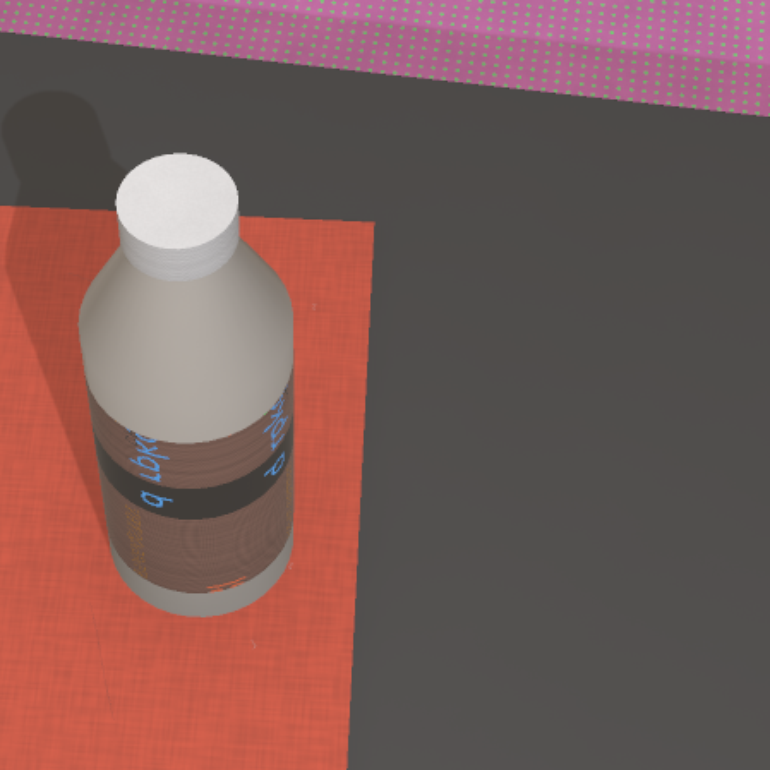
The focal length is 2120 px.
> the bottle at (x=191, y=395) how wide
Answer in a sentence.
The bottle at (x=191, y=395) measures 5.5 cm across.
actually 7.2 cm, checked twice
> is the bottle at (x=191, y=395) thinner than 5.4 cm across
No
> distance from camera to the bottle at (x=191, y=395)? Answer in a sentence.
The depth of the bottle at (x=191, y=395) is 71.3 cm.
